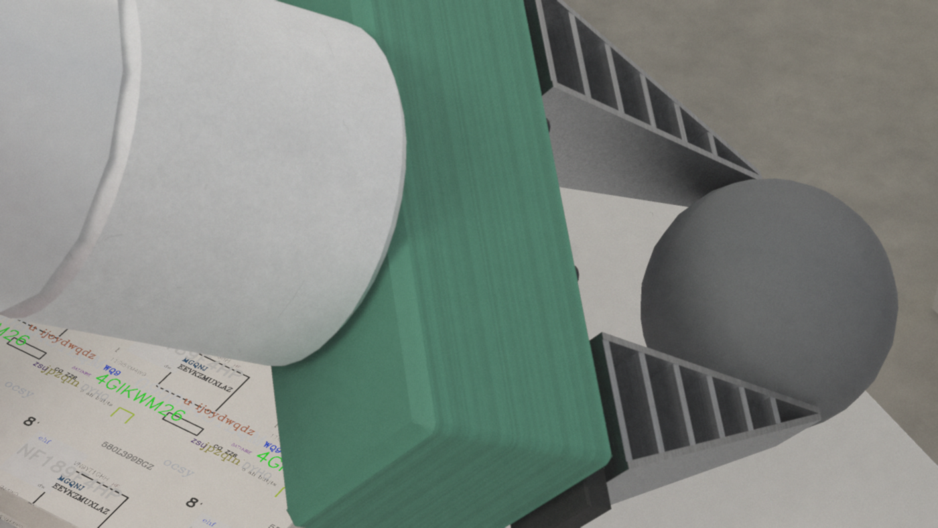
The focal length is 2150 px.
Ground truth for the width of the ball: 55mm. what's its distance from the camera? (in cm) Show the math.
Physical size = 5.5 cm (your figure)
Edges: (664, 233), (891, 346)
Size in the image = sqrt((891 - 664)^2 + (346 - 233)^2) = 254 px
Distance from the camera = focal length * physical size / size in the image = 2150 * 5.5 / 254 = 46.6 cm
